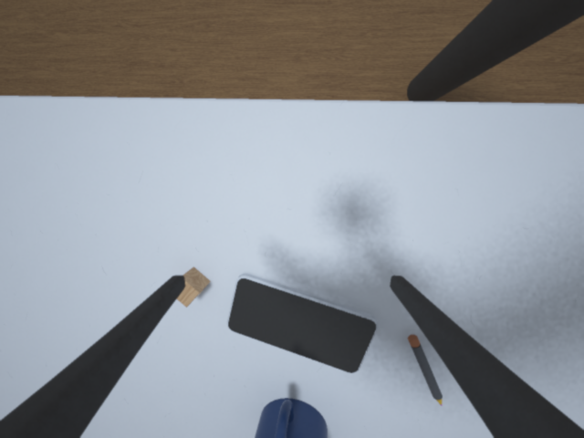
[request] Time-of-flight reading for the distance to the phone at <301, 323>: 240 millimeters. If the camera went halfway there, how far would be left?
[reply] 120 millimeters.
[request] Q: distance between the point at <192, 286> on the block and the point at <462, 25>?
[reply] Around 951 millimeters.
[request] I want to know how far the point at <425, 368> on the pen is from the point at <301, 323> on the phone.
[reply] Around 126 millimeters.
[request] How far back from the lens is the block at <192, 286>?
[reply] Around 233 millimeters.
